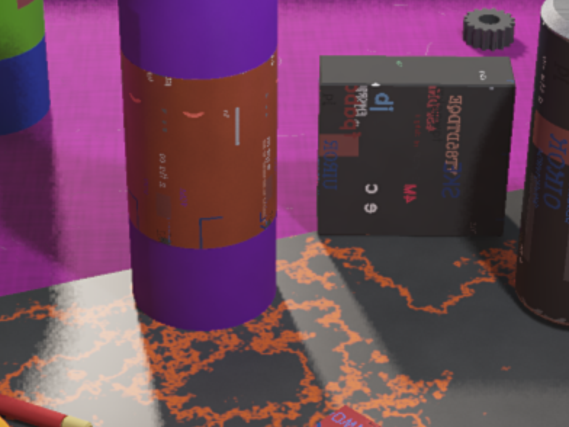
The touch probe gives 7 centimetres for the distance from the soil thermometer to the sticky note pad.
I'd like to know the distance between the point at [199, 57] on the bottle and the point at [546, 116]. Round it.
13 centimetres

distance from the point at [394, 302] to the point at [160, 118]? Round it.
13 centimetres

